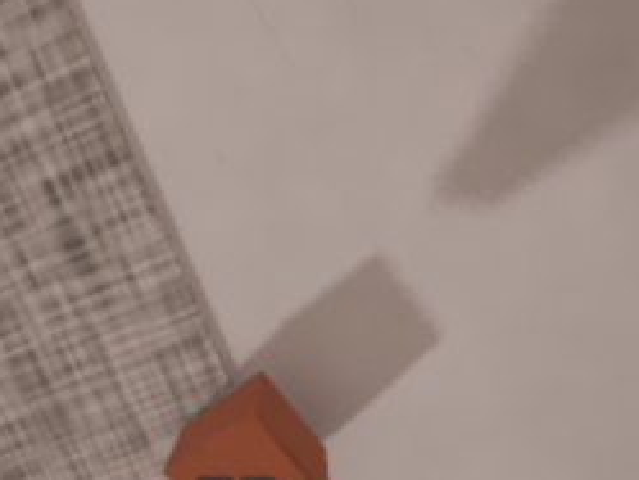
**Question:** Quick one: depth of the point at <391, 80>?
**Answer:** About 175 mm

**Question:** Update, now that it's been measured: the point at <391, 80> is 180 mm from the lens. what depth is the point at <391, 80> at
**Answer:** 180 mm

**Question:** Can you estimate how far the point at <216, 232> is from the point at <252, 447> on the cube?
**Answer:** About 62 mm

